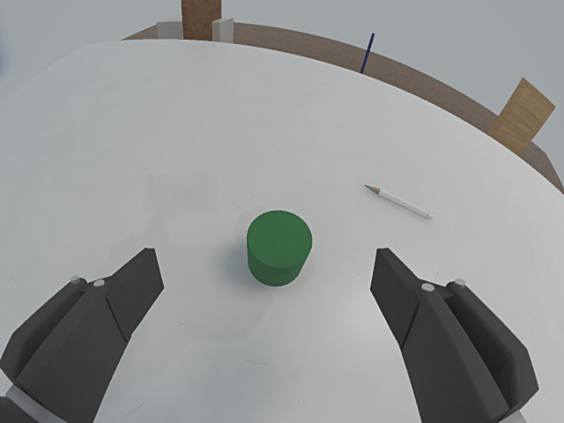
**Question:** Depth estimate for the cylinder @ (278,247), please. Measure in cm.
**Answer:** 17.1

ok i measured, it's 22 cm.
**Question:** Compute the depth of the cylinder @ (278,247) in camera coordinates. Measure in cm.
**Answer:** 22

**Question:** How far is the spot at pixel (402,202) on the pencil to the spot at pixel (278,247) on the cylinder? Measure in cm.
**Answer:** 21.8

